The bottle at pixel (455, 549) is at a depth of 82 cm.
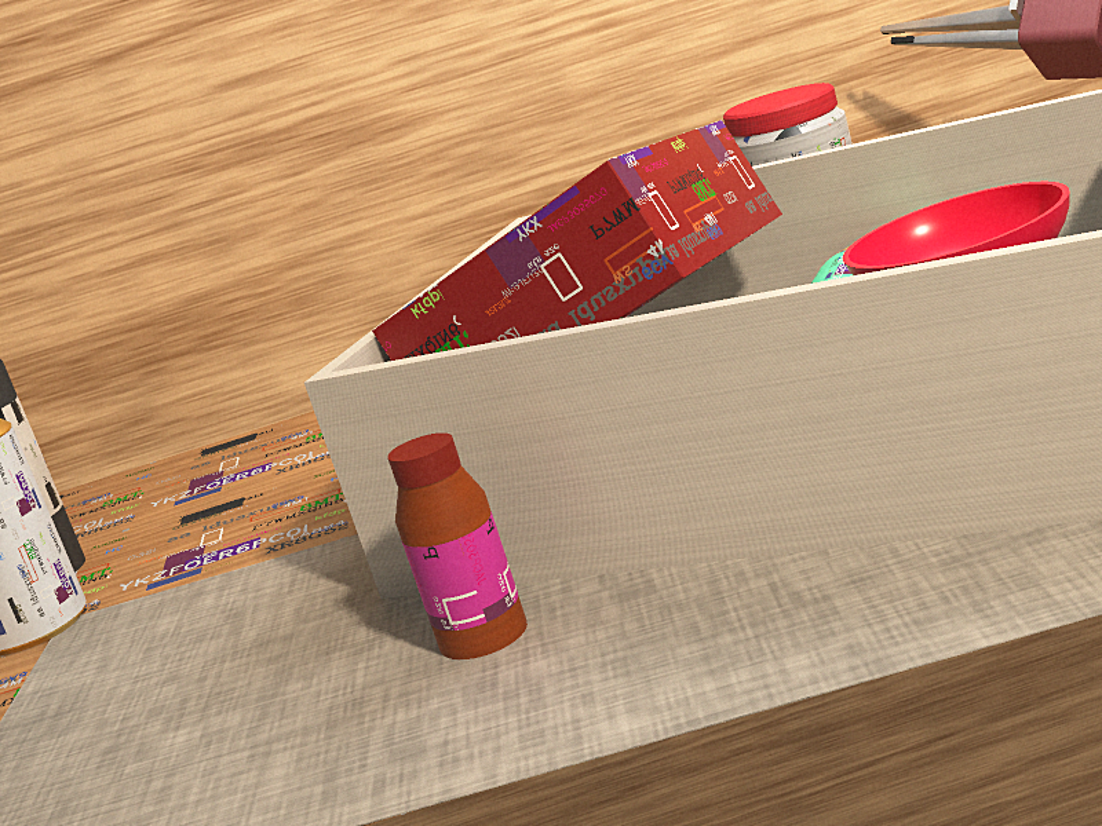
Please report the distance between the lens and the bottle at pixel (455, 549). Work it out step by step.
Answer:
Depth: about 82.0 cm, as given
So the depth is 82.0 cm.
